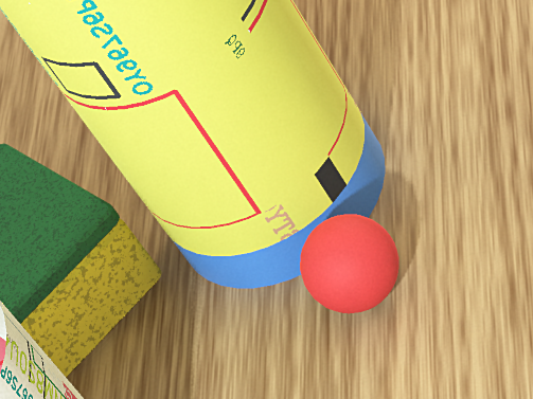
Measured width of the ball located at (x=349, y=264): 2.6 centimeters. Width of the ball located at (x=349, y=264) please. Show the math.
Actual span ≈ 2.6 cm, as given
Answer: 2.6 cm
